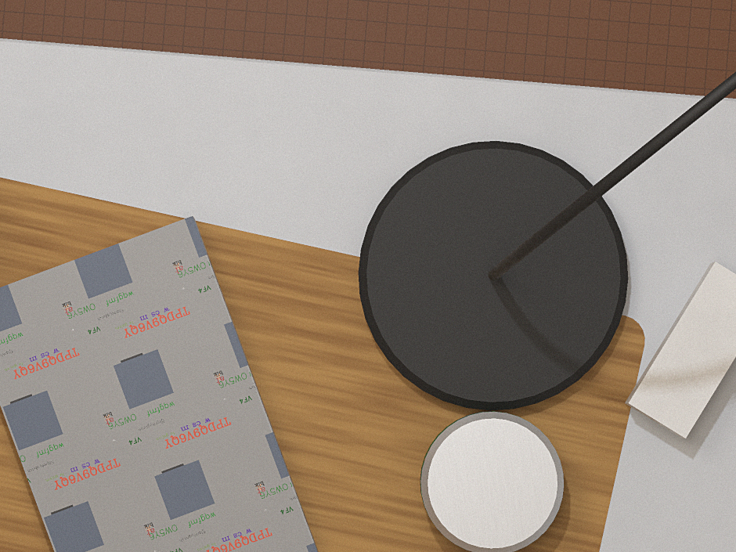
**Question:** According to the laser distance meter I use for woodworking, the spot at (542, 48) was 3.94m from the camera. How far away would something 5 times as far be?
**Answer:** Going by the figure you gave, it's 19.7m.

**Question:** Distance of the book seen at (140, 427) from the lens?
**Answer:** 2.82m from the camera.

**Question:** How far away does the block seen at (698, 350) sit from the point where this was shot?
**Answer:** It's 2.82m away.

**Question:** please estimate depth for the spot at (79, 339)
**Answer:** That's 2.82m.

